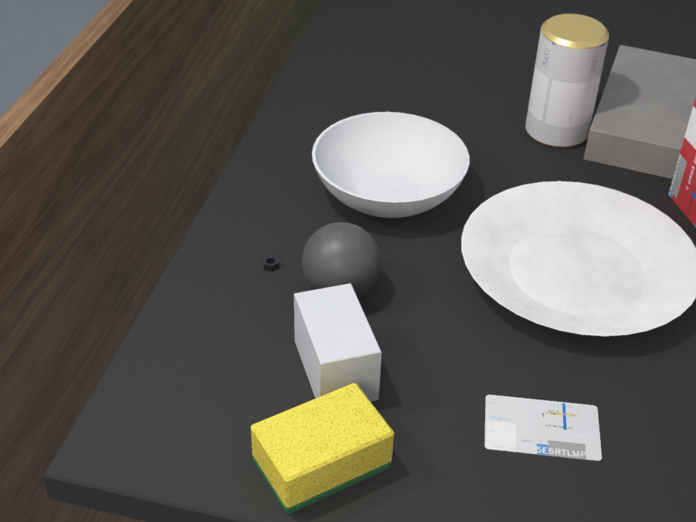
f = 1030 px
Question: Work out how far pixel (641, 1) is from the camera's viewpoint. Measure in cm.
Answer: 132.3 centimetres

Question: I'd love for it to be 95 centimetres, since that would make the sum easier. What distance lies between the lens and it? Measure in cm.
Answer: 132.3 centimetres

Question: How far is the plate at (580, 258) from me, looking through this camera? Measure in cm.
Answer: 92.6 centimetres

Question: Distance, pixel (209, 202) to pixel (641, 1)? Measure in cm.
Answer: 67.2 centimetres

